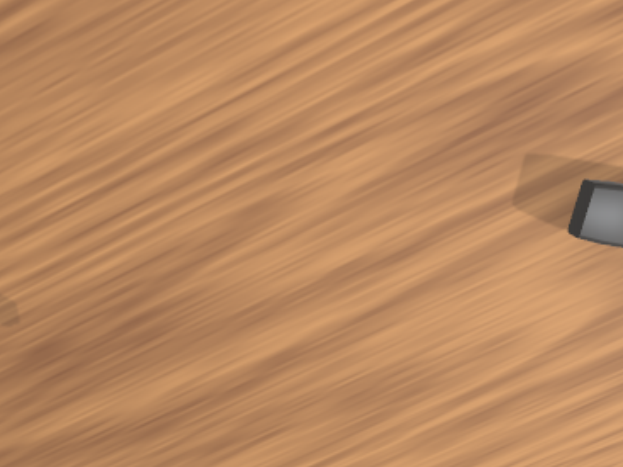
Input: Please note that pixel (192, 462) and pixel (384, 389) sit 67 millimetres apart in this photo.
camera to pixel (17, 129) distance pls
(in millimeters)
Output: 175 millimetres.
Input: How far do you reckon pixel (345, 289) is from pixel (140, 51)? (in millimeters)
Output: 89 millimetres.
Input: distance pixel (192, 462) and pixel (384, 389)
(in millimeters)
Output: 67 millimetres.
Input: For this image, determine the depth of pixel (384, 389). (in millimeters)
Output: 202 millimetres.
